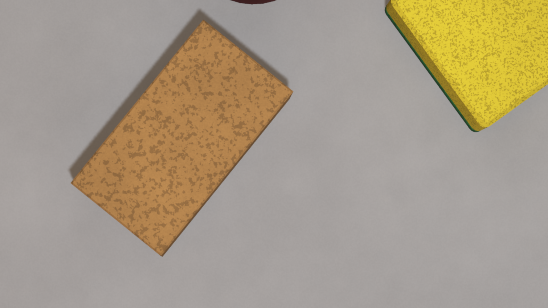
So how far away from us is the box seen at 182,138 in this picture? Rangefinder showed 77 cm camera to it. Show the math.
Depth = 77.0 cm (given)
There's nothing to calculate: the depth is 77.0 cm.
